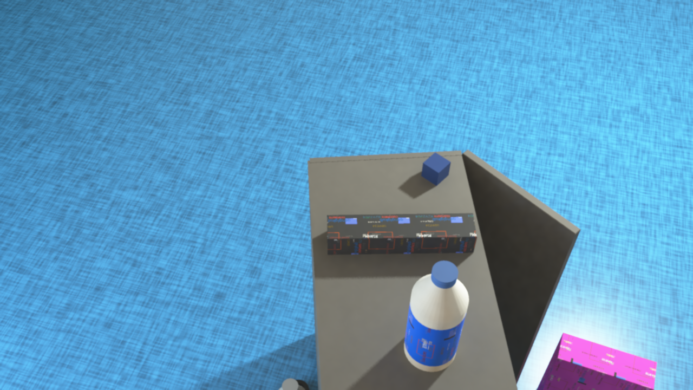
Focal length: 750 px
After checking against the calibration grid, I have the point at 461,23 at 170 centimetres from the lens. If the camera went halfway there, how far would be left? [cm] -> 85 centimetres
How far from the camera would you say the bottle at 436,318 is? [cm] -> 63.5 centimetres
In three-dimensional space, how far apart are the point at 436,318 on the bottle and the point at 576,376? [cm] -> 45.2 centimetres
